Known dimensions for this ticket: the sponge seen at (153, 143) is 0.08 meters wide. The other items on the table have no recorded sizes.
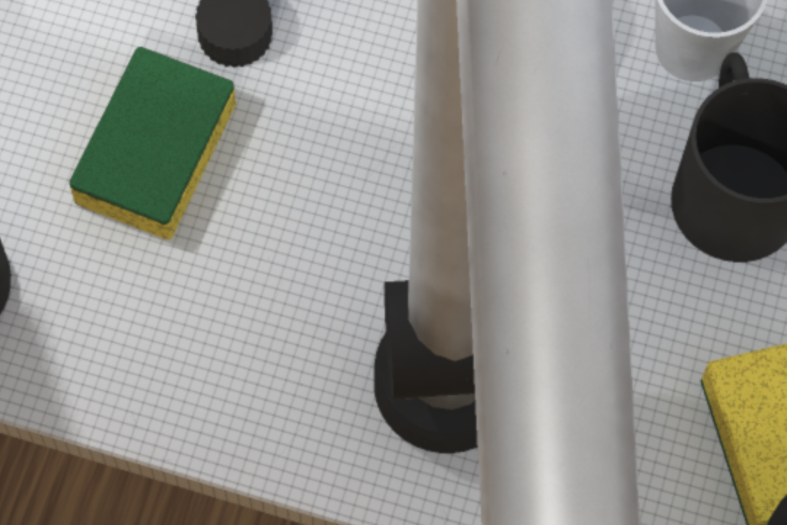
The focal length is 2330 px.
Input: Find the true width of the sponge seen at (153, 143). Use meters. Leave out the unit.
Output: 0.08
